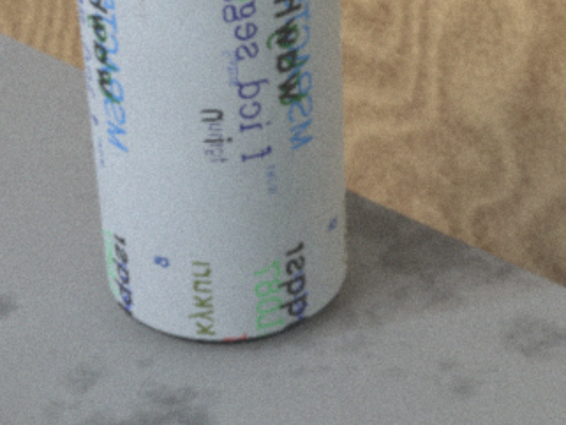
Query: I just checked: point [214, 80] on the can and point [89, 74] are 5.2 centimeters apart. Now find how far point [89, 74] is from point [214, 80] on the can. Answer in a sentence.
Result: The straight-line distance between point [214, 80] on the can and point [89, 74] is 5.2 centimeters.
